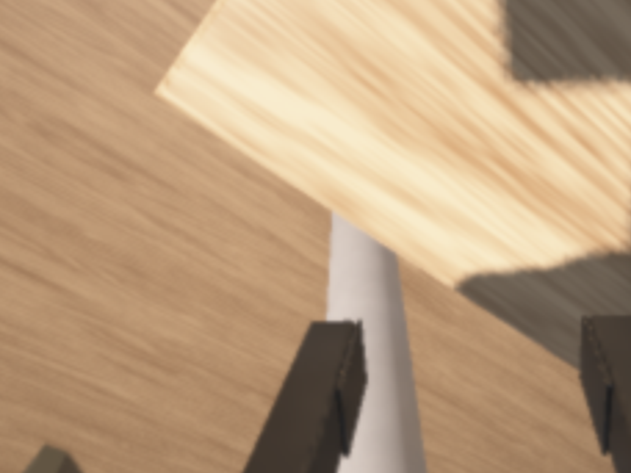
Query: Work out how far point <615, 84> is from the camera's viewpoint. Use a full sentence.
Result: The camera sees point <615, 84> at a depth of 14.7 cm.
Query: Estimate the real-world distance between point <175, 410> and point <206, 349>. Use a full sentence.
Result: Measured point to point, point <175, 410> and point <206, 349> are 16.7 cm apart.
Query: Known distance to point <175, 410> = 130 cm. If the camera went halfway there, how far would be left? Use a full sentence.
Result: It works out to 65 cm.
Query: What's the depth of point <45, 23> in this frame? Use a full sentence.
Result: Point <45, 23> has a depth from the camera of 94.7 cm.
